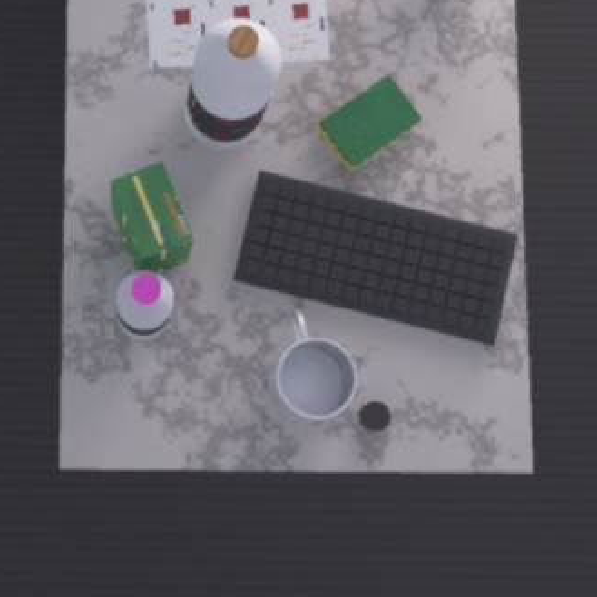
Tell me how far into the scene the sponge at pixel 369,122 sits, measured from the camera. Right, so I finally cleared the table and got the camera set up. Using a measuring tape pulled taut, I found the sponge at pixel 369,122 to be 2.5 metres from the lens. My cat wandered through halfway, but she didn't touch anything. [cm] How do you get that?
Distance = 250.0 cm (as stated)
No estimate is needed, so the answer is 250.0 cm.
